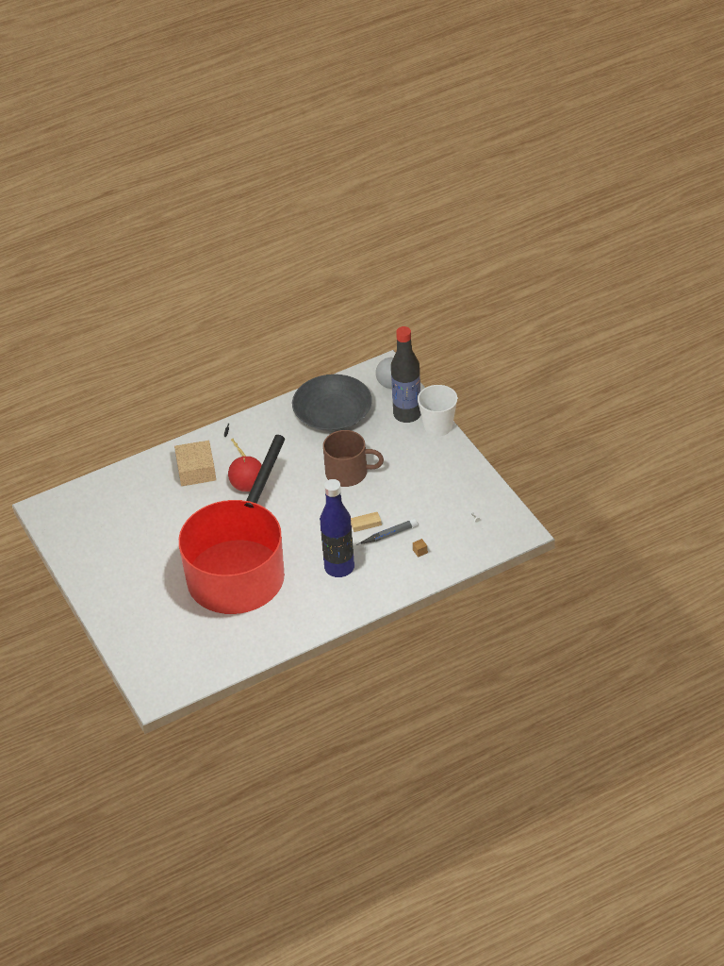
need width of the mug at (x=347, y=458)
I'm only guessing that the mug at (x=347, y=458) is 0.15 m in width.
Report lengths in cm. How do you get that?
Distance from the camera ≈ 408.9 cm
Opposite edges: (325, 440), (365, 476)
Size in pixels = √((365 - 325)² + (476 - 440)²) = 54 px
Focal length ≈ 1990 px
Actual size = distance from the camera · size in pixels / focal length = 408.9 · 54 / 1990 = 11.1 cm
